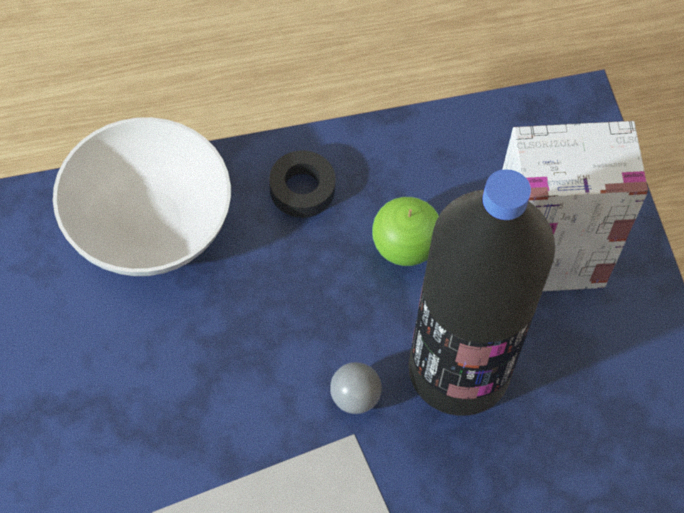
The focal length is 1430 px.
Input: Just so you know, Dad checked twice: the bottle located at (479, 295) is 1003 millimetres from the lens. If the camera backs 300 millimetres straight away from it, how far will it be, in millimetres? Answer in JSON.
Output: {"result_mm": 1303}
